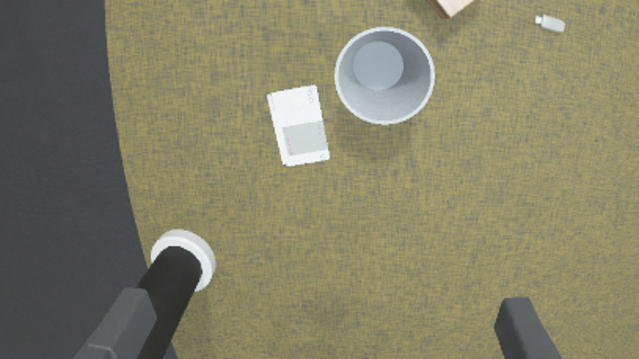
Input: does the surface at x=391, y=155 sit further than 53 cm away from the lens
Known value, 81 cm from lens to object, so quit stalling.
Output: yes
